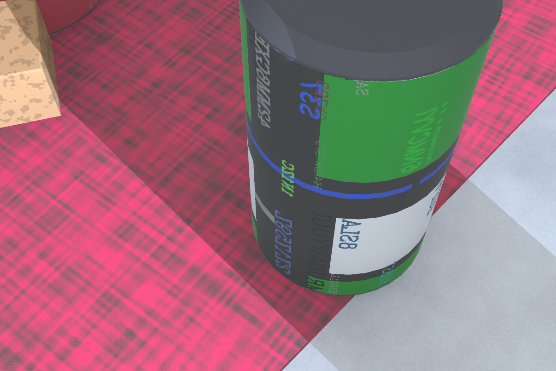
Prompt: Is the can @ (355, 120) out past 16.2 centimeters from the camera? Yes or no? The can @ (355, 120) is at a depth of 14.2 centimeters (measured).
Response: no

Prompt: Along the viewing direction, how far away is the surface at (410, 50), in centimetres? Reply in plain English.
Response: That's 13.1 centimeters.

